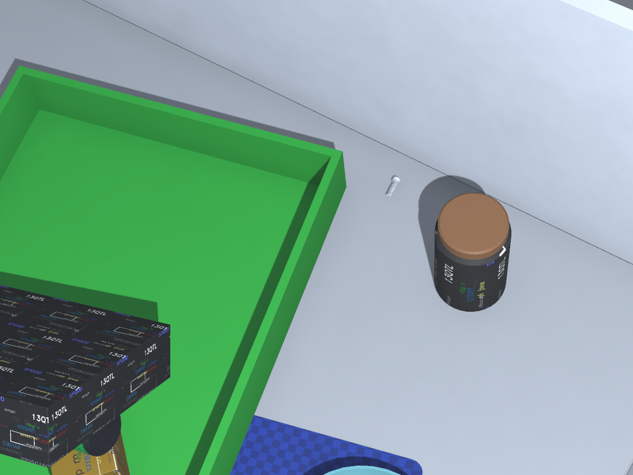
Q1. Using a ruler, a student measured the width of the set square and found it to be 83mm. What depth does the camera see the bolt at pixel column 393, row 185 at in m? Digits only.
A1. 1.484

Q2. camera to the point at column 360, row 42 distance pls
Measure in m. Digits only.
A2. 1.373

